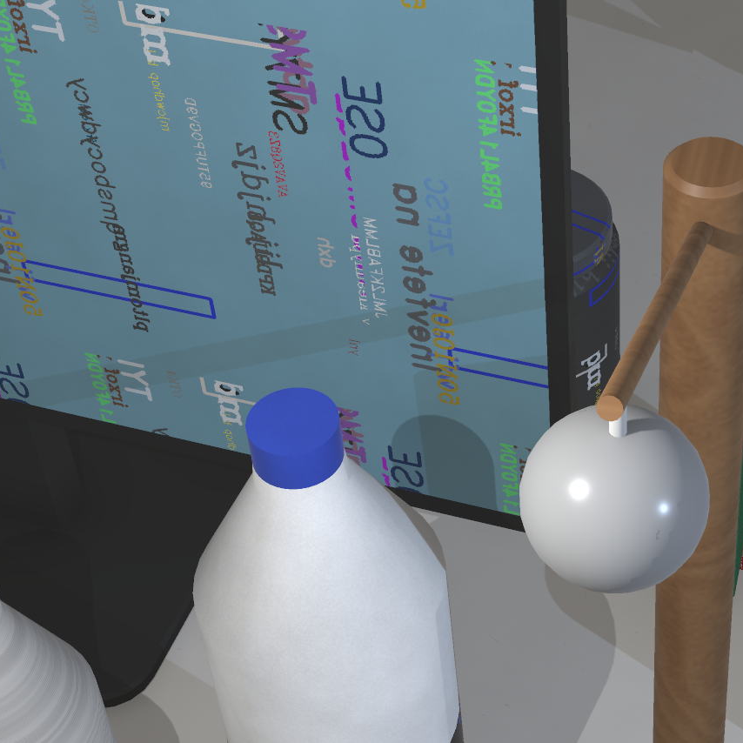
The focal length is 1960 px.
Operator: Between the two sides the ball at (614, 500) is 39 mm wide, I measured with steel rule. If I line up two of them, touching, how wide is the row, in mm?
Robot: 78 mm
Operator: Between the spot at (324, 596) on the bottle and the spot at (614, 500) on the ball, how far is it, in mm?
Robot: ~265 mm
